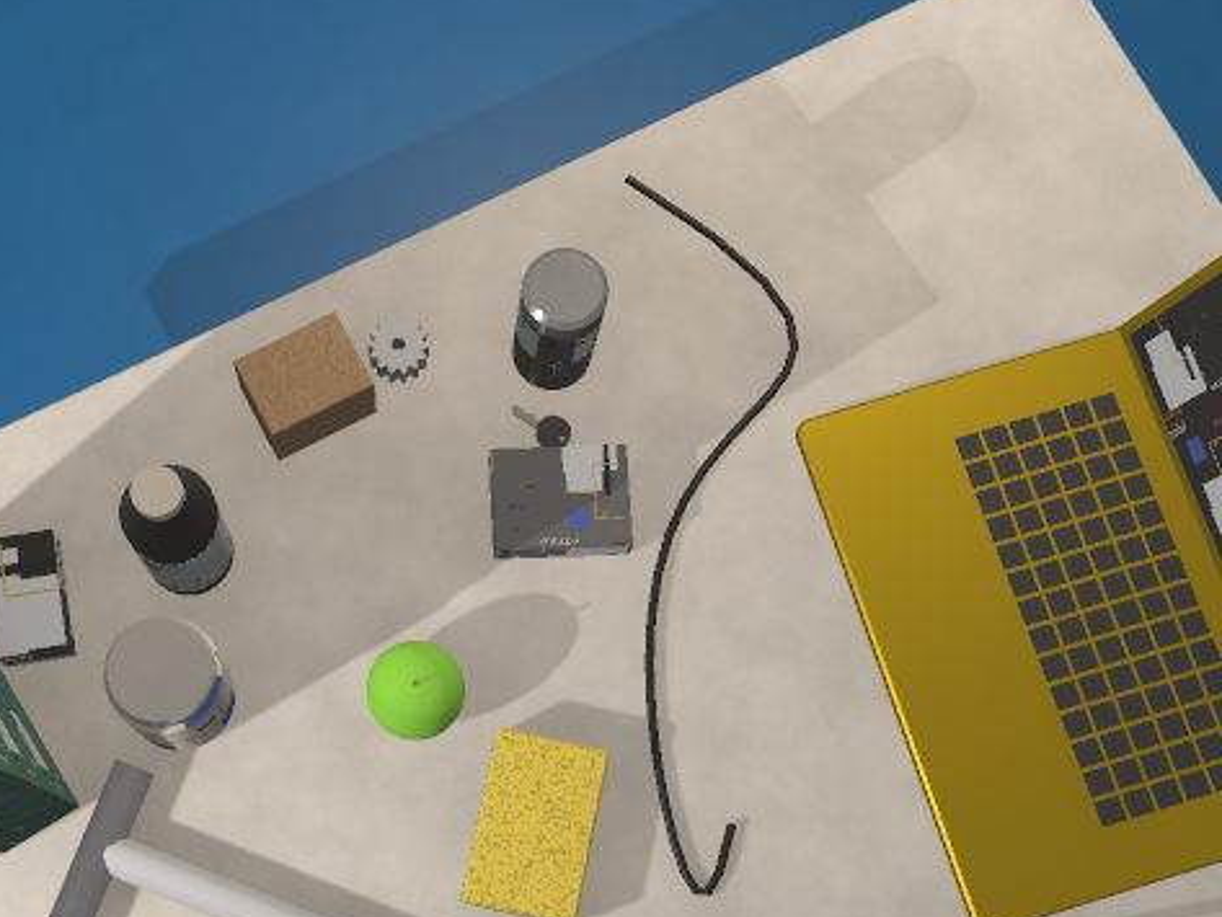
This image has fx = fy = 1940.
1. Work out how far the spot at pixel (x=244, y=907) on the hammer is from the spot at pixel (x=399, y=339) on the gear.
381 mm.
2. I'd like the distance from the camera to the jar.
1138 mm.
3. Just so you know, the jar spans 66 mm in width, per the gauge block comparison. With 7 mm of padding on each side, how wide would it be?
80 mm.
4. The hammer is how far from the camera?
1198 mm.
